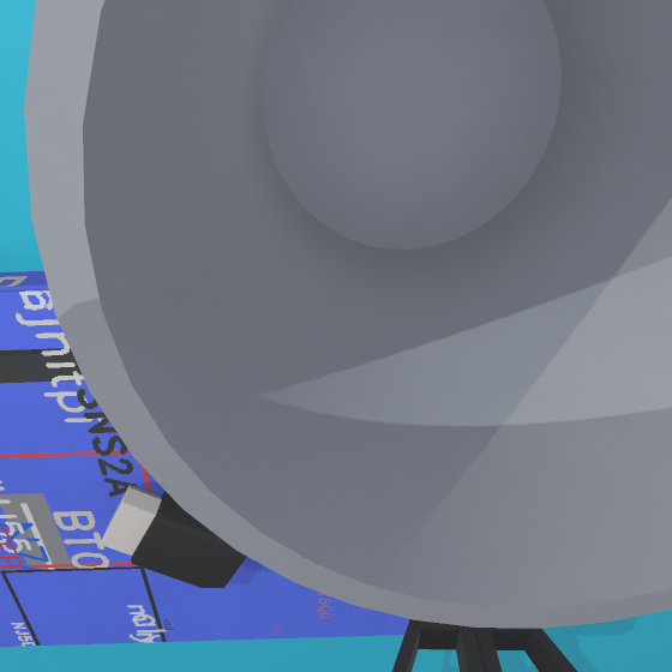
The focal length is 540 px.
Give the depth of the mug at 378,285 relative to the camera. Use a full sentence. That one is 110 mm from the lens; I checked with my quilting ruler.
The camera sees the mug at 378,285 at a depth of 110 mm.
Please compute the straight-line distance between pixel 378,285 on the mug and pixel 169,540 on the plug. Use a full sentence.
The 3D distance between pixel 378,285 on the mug and pixel 169,540 on the plug comes to 96 mm.
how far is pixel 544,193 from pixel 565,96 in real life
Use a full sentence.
The segment joining pixel 565,96 and pixel 544,193 has a length of 20 mm.
